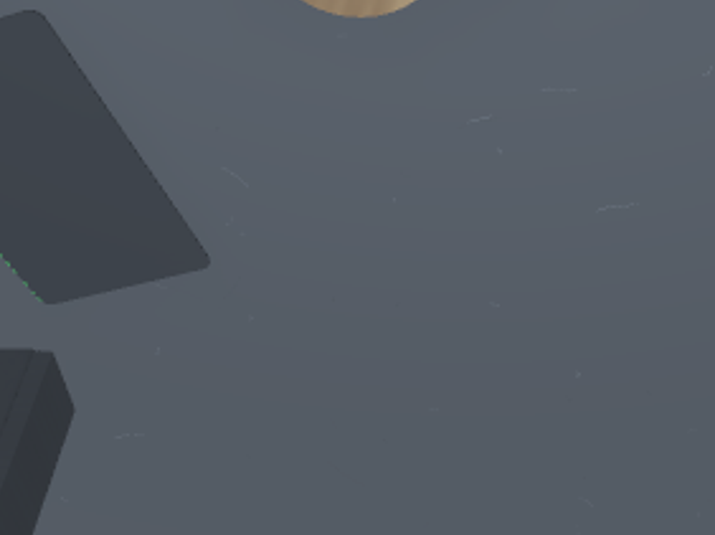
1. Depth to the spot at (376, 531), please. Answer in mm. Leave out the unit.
387
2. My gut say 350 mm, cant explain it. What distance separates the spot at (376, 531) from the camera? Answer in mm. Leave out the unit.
387
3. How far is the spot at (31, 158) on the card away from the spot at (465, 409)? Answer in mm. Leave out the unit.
150
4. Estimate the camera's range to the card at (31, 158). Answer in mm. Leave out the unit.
270
